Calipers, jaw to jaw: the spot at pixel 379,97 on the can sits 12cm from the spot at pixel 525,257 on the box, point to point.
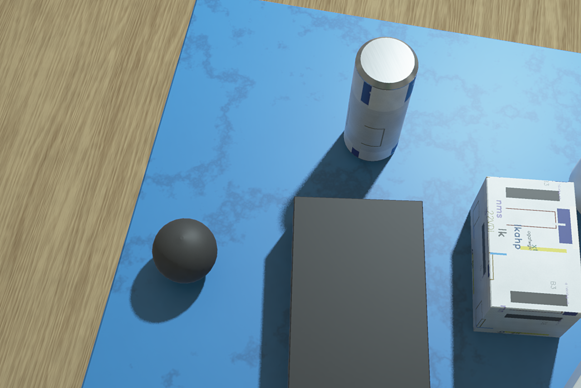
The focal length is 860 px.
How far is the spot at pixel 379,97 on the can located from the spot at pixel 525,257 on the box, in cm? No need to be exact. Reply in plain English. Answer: It's 12cm, as stated.
